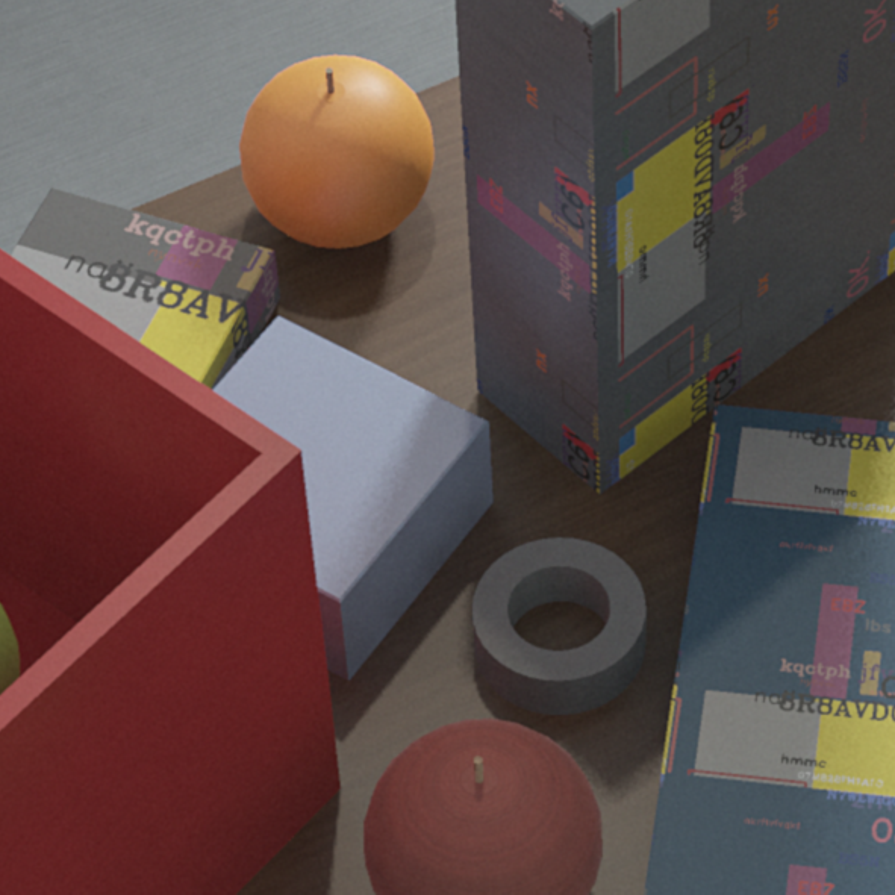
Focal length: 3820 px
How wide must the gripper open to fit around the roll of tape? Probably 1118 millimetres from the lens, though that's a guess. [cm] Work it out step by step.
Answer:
Depth ≈ 117.5 cm
Edges: (473, 626), (644, 626)
Span in pixels = 644 - 473 = 171 px
True span = depth · span in pixels / focal length = 117.5 · 171 / 3820 = 5.3 cm
